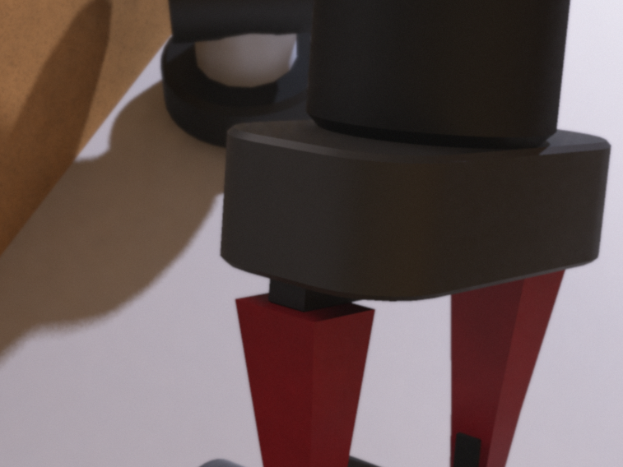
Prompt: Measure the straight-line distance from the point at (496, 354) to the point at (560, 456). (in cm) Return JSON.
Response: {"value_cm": 32.8}

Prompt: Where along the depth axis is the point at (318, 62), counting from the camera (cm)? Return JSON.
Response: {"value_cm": 29.7}

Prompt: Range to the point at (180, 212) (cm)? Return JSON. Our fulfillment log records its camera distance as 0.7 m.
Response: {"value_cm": 70}

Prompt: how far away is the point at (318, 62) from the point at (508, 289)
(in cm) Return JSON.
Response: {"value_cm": 7.6}

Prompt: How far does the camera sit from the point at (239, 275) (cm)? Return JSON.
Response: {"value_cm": 67}

